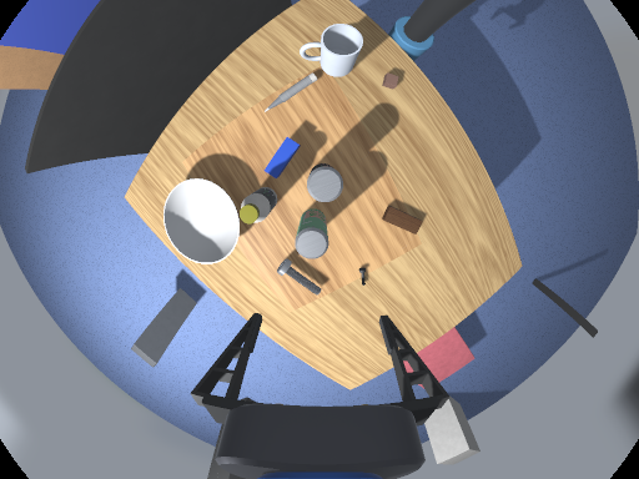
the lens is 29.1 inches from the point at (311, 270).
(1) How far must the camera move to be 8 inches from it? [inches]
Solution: 21.1 inches
